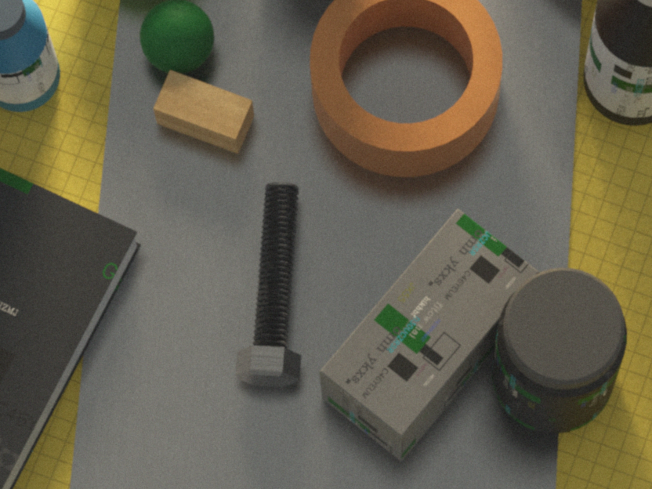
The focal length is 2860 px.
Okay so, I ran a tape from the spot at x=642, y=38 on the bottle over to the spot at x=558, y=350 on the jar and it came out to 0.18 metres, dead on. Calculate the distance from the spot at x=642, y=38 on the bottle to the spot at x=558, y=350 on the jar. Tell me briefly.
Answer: From what you told me, 0.18 metres.
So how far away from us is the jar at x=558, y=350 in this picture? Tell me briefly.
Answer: It's 1.52 metres away.
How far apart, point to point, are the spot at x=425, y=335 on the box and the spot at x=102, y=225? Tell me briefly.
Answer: Straight line: 0.2 metres.
